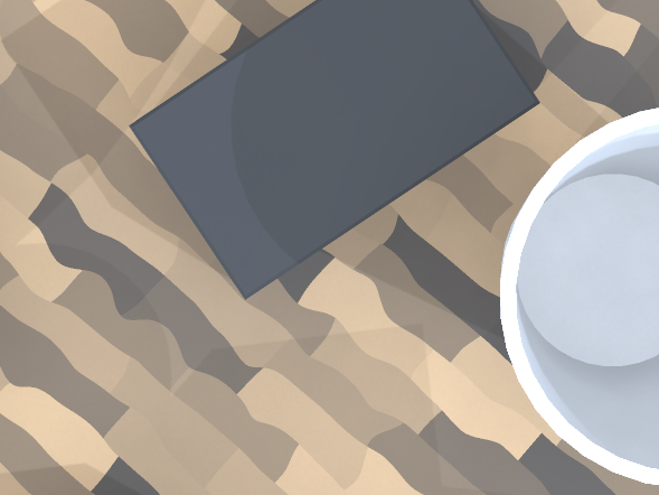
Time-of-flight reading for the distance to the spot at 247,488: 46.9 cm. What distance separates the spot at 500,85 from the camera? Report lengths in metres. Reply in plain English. The depth is 0.432 metres.
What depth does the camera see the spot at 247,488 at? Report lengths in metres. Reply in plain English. Depth: 0.469 metres.
